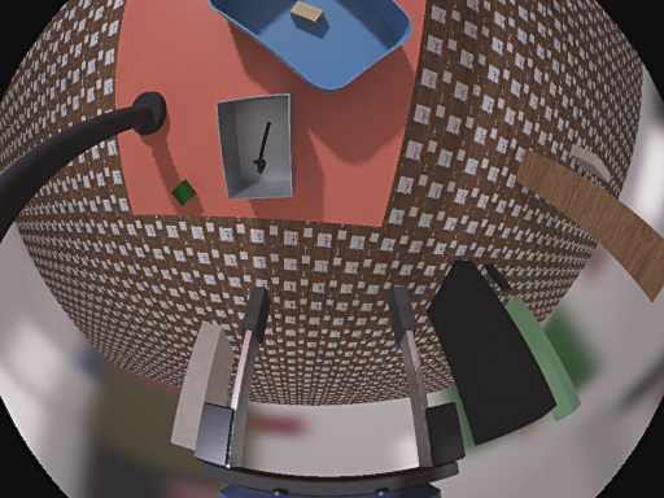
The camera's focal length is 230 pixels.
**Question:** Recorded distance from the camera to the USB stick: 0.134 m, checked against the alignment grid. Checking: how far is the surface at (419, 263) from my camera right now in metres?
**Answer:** 1.588

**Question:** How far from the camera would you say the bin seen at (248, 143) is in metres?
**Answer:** 0.353

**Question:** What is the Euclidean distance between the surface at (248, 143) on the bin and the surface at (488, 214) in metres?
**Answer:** 1.646

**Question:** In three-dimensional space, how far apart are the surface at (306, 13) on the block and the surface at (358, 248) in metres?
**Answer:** 1.322

